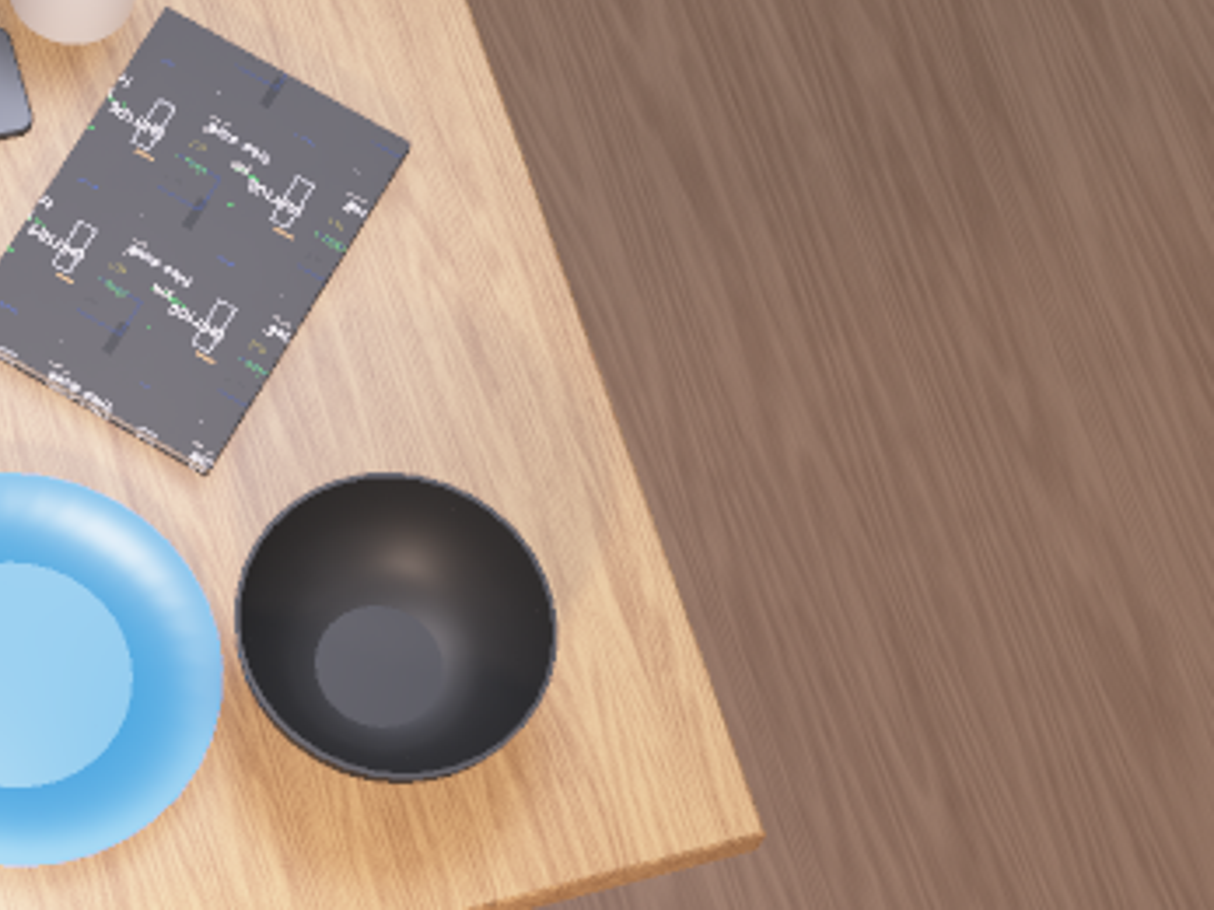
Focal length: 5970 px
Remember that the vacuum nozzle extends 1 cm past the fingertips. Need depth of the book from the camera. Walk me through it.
Physical size ≈ 16.1 cm
Opposite edges: (65, 165), (306, 315)
Apparent size = √((306 − 65)² + (315 − 165)²) = 284 px
Distance = focal length × physical size / apparent size = 5970 × 16.1 / 284 = 338.4 cm
